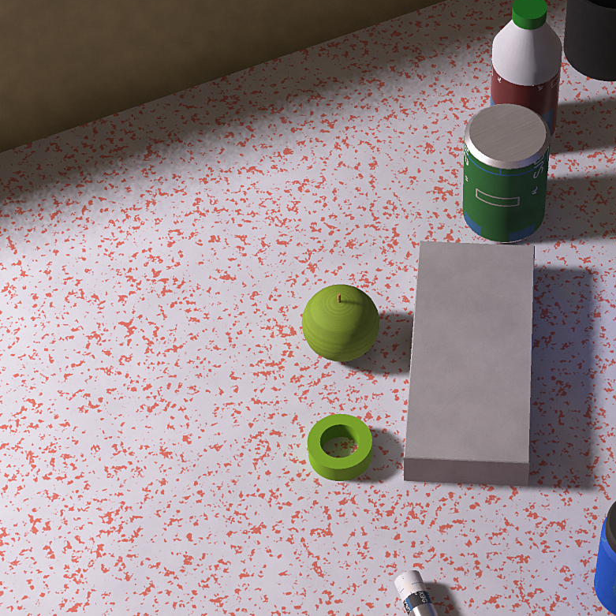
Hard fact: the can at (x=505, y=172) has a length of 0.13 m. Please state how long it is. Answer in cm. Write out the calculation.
True size: about 13.0 cm (your figure)
There's nothing to calculate: the length is 13.0 cm.
